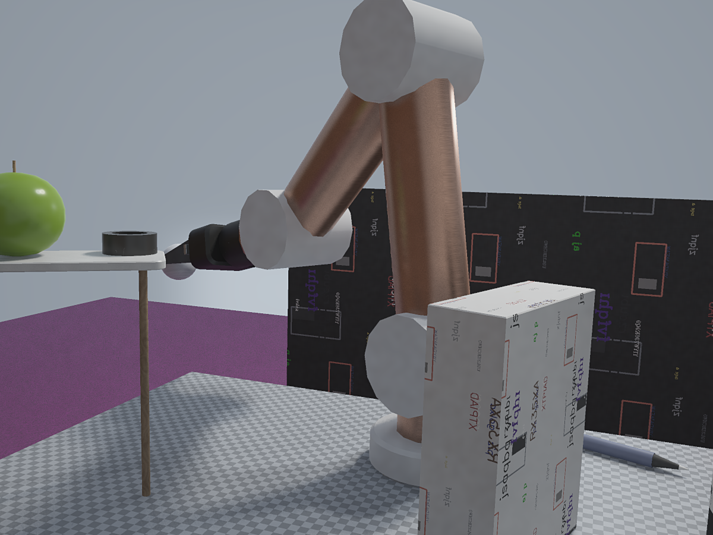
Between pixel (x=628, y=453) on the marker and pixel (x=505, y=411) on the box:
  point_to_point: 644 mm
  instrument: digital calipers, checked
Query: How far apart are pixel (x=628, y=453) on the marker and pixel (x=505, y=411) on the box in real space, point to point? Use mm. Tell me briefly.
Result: According to the information above, 644 mm.
